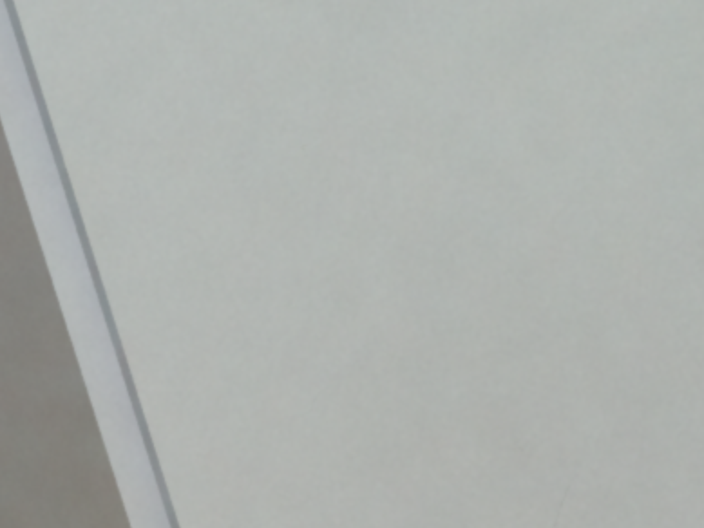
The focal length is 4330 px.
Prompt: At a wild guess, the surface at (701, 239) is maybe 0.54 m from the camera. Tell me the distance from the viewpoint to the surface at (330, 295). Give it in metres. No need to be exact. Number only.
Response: 0.46

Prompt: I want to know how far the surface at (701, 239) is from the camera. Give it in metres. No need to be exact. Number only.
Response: 0.47

